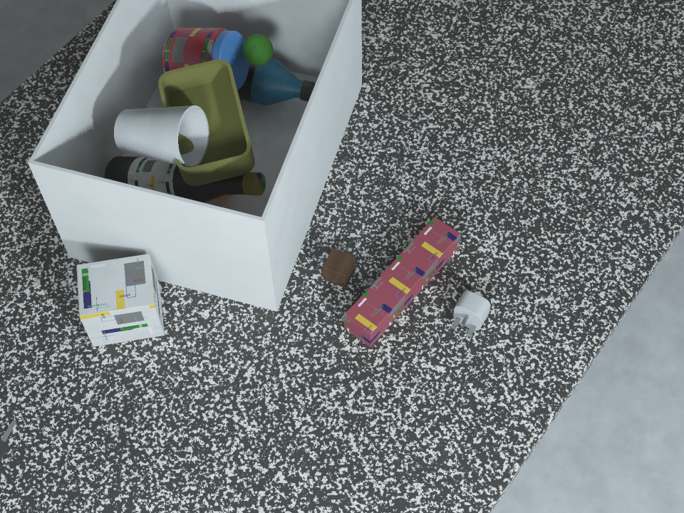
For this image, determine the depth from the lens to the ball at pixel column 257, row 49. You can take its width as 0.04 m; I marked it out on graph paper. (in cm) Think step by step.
True size ≈ 4.0 cm (given)
Edge pixels: (242, 49), (272, 49)
Apparent size = 272 - 242 = 30 px
Focal length ≈ 1110 px
Depth = focal length * true size / apparent size = 1110 * 4.0 / 30 = 148.0 cm
